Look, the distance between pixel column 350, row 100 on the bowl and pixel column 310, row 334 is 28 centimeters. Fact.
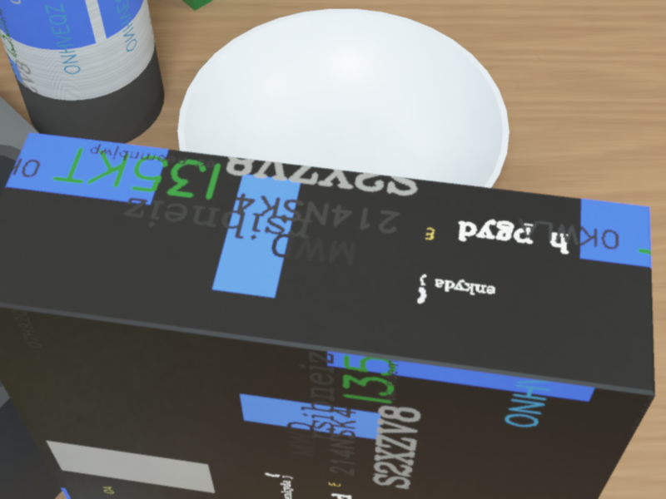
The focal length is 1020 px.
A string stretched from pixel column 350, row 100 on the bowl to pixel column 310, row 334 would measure 28 centimeters.
